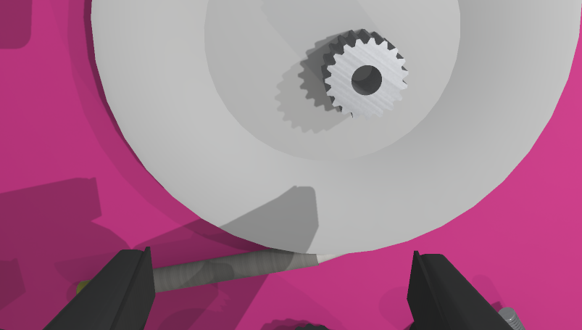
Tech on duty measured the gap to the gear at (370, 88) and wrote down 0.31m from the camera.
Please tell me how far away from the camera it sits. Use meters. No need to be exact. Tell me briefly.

Depth: 0.31m.

